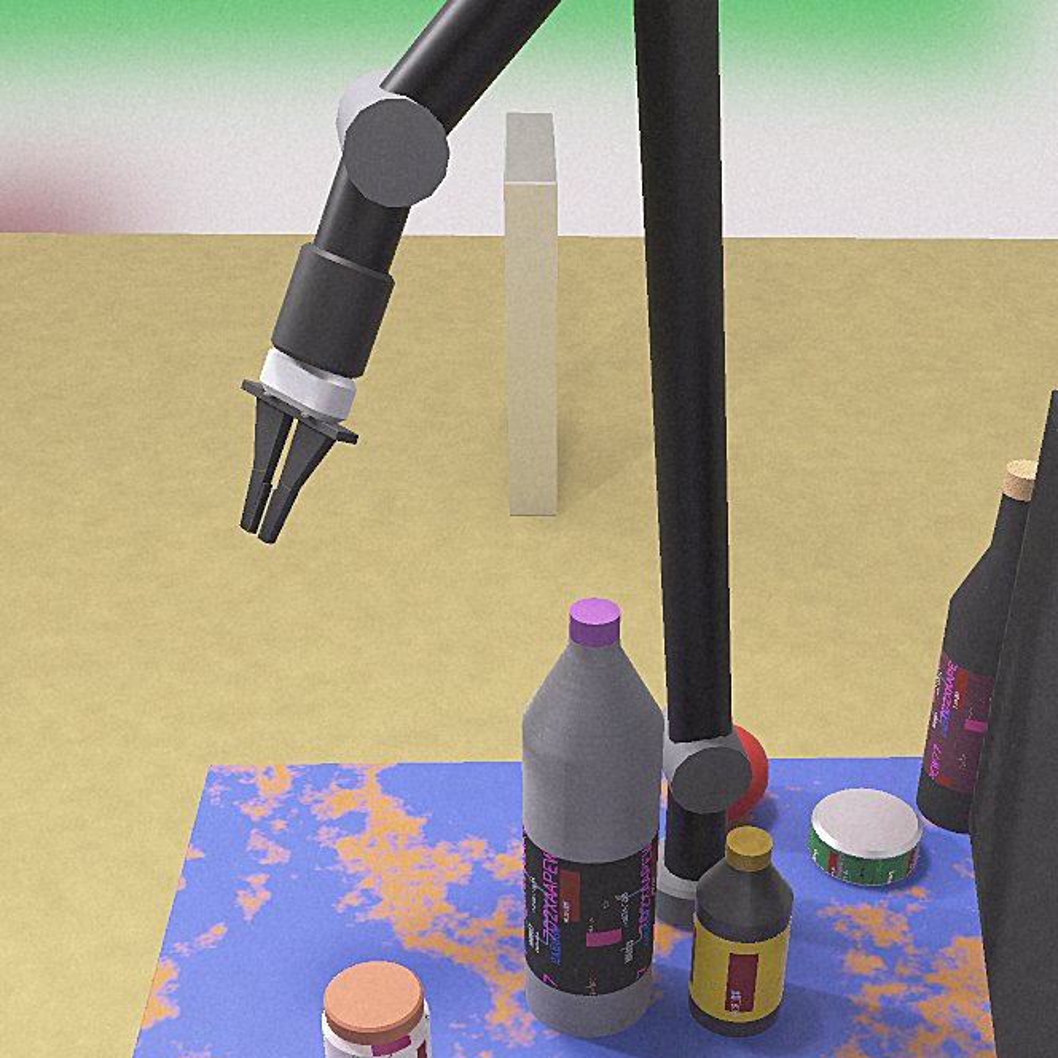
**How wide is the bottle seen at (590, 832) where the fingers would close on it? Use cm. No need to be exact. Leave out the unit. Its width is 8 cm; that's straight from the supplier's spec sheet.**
8

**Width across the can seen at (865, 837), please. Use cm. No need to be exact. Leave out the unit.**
8

